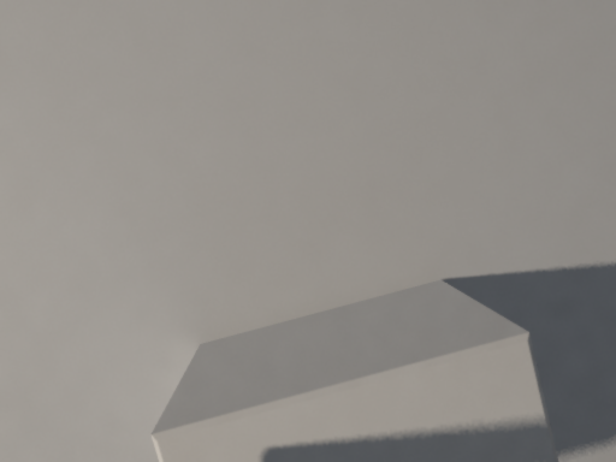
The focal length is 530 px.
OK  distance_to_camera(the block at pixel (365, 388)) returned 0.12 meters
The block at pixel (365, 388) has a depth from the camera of 0.12 meters.
